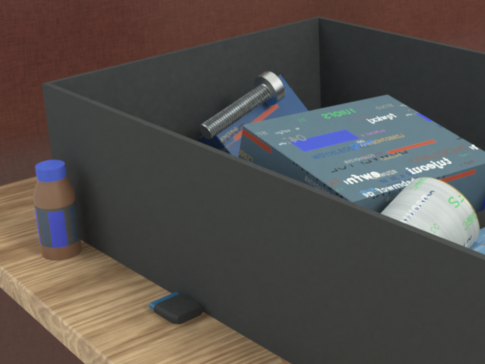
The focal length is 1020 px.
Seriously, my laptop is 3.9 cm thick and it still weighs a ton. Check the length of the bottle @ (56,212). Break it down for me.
Distance from the camera ~ 106.9 cm
Opposite edges: (49, 160), (63, 259)
Span in the image = sqrt((63 - 49)**2 + (259 - 160)**2) = 100 px
Physical span = distance from the camera * span in the image / focal length = 106.9 * 100 / 1020 = 10.5 cm
